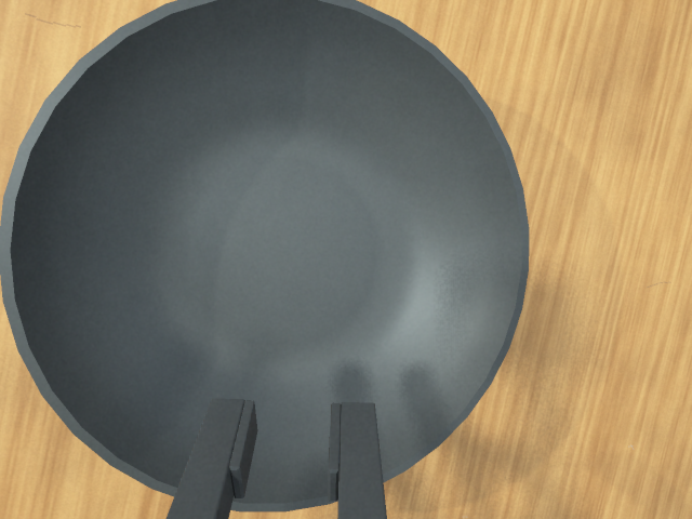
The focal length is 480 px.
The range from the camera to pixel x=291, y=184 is 179mm.
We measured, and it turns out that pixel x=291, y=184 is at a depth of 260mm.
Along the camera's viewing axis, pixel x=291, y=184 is 260mm out.
